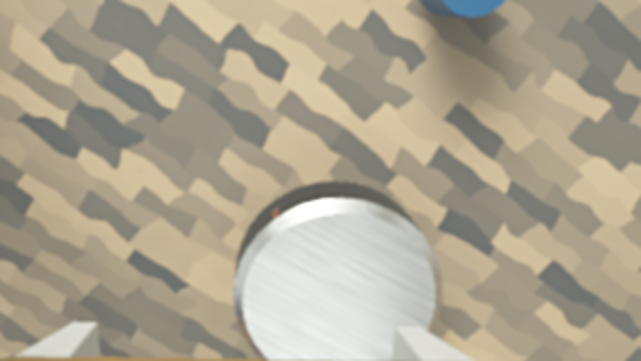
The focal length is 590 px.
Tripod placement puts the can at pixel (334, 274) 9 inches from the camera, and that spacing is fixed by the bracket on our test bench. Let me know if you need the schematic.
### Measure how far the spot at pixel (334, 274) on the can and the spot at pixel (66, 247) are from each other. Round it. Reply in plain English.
I get 5 inches.

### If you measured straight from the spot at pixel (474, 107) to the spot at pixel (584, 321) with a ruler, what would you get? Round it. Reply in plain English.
Straight line: 4 inches.

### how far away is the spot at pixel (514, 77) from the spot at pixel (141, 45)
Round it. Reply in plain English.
Straight line: 6 inches.

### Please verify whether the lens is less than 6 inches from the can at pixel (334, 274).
no

